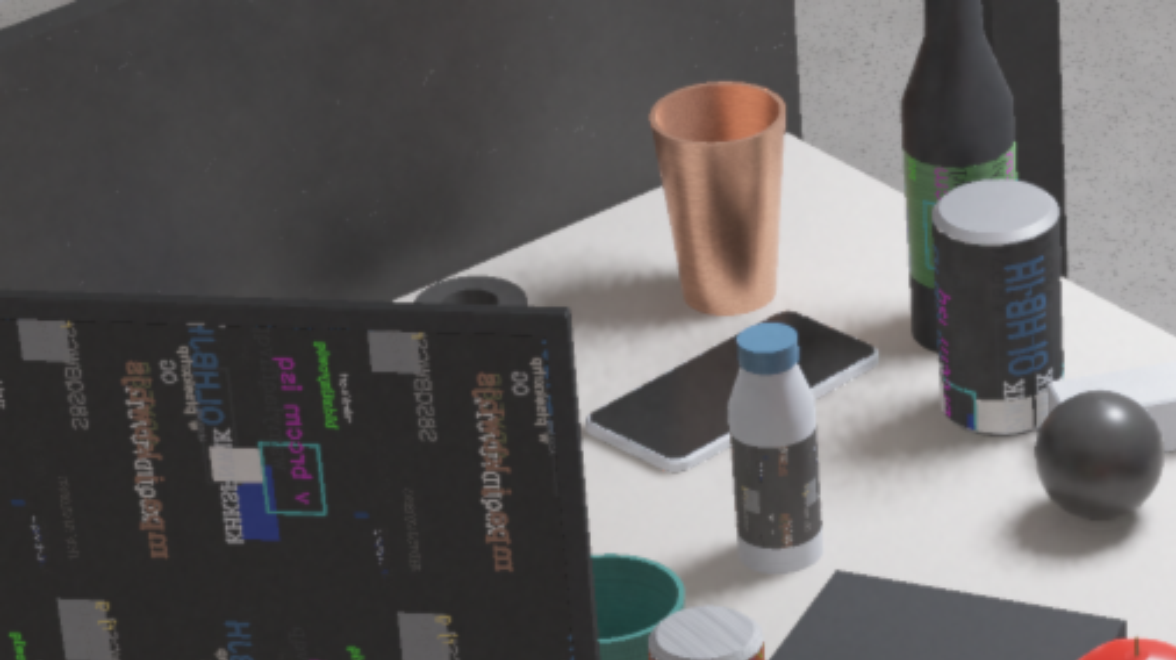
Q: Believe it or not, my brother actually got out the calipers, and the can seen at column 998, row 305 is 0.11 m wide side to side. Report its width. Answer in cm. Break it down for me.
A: Actual size ≈ 11.0 cm, as given
Answer: 11.0 cm
